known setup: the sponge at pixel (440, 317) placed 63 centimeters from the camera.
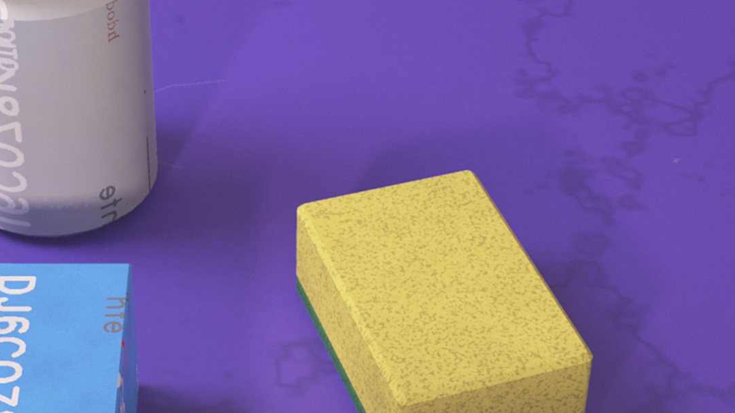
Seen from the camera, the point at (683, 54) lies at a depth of 82 centimeters.
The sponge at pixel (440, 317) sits 63 centimeters from the camera.
